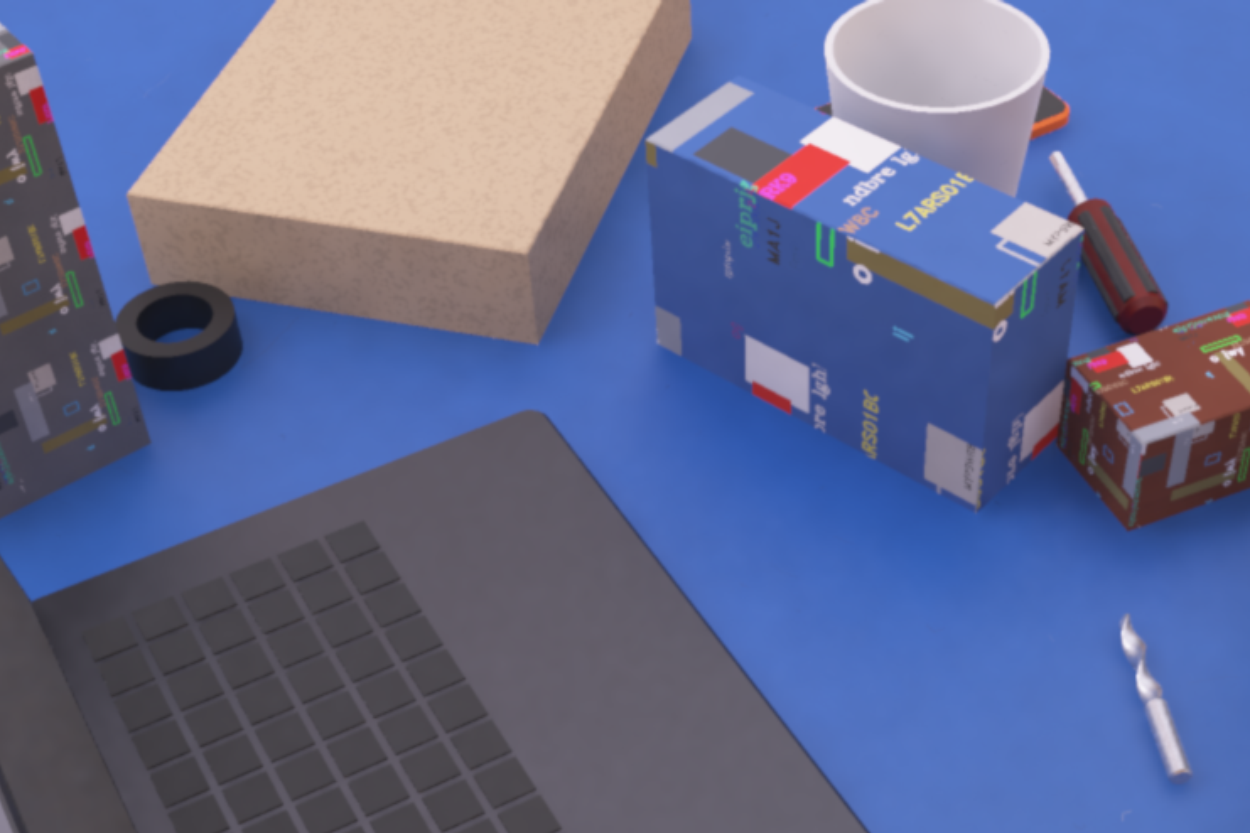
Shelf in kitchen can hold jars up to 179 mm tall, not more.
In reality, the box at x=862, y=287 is 117 mm wide.
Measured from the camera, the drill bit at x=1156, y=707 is 717 mm away.
